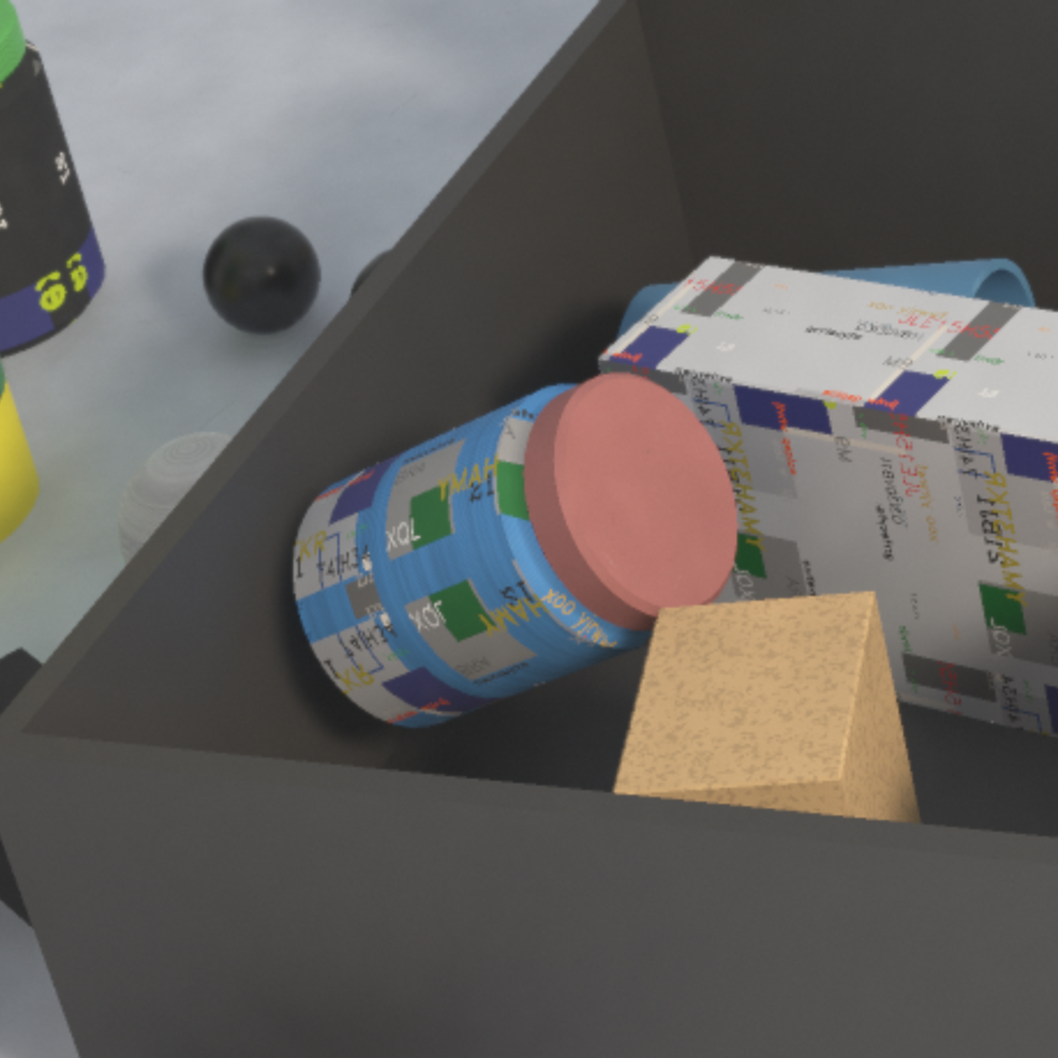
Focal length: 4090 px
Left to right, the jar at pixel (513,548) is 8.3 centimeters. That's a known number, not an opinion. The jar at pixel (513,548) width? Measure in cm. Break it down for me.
True size: about 8.3 cm (your figure)
There's nothing to calculate: the width is 8.3 cm.
